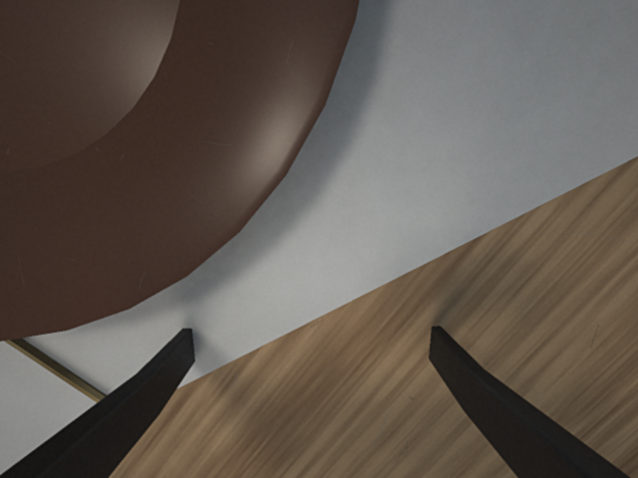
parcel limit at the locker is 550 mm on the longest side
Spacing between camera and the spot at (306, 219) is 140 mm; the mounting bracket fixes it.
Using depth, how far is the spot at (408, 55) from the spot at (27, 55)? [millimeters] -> approximately 164 mm
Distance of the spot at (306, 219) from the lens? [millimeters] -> 140 mm
